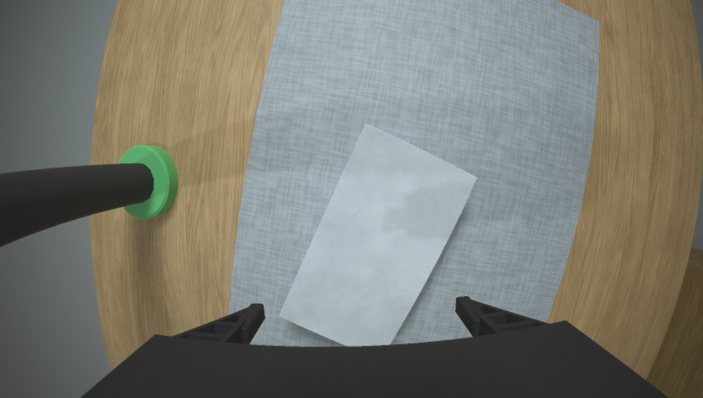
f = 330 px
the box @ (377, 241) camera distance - 29.4 cm.
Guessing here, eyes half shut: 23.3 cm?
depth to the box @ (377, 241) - 29.4 cm.
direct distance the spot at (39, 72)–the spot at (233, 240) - 199.4 cm.
